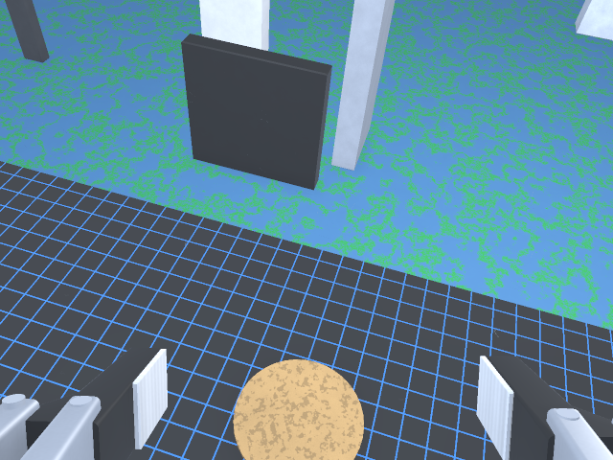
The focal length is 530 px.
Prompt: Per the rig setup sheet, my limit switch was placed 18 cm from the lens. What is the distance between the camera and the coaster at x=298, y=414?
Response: 41.6 cm

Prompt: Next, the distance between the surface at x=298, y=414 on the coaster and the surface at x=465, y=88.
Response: 229.8 cm

